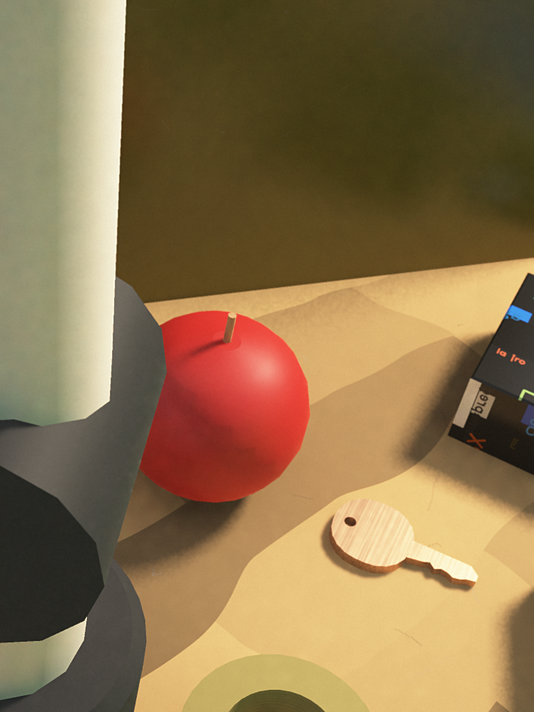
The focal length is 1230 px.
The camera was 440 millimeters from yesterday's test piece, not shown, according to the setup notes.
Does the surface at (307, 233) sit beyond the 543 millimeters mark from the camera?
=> No
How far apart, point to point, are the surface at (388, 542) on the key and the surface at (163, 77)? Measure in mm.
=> I get 165 millimeters.
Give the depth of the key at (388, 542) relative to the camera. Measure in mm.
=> About 391 millimeters.
